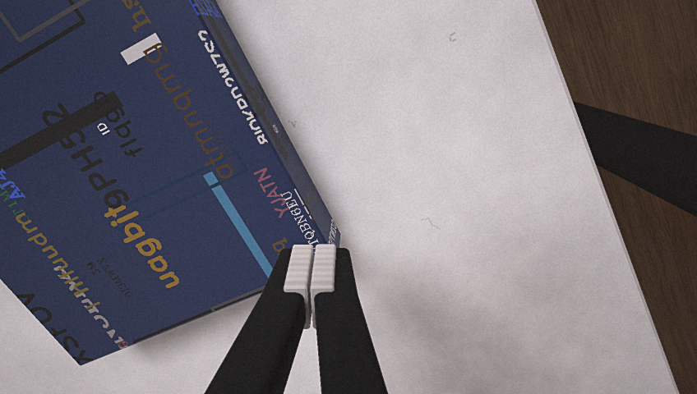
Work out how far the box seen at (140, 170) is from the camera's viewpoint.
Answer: 13.2 cm
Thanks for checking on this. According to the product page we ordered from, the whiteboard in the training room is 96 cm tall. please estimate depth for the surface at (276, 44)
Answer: 14.2 cm
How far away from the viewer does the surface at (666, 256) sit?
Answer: 105.2 cm
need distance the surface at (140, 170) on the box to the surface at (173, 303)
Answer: 5.4 cm
